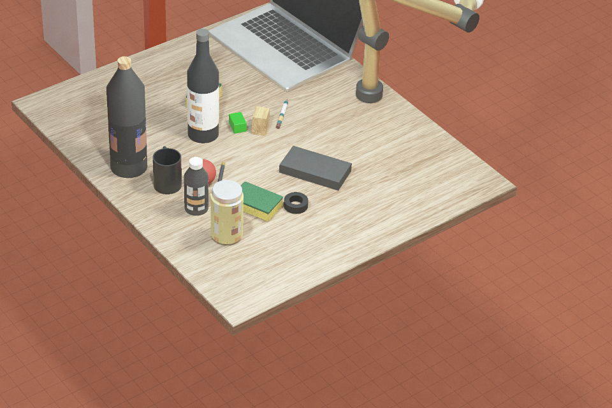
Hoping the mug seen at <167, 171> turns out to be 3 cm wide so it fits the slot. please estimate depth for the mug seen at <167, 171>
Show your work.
Real size ≈ 6.5 cm
Edge pixels: (153, 170), (181, 170)
Apparent size = 181 - 153 = 28 px
Focal length ≈ 1640 px
Depth = focal length × real size / apparent size = 1640 × 6.5 / 28 = 380.7 cm
